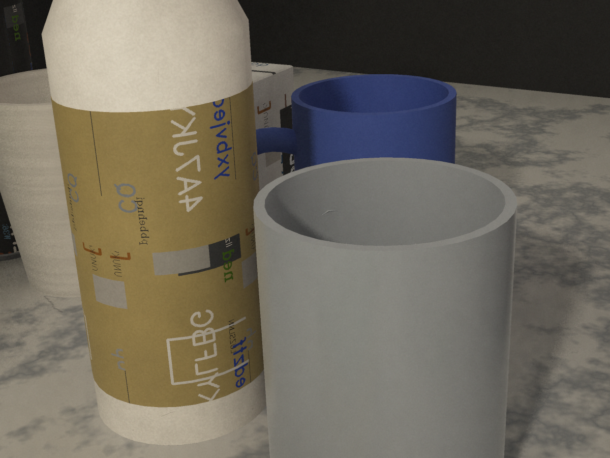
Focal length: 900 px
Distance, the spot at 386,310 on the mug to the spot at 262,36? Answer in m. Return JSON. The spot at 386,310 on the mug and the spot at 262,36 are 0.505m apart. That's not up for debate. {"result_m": 0.505}
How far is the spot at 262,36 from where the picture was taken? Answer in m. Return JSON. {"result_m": 0.645}
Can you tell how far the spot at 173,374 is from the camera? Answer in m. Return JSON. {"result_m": 0.223}
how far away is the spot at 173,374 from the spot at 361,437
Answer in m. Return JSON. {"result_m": 0.063}
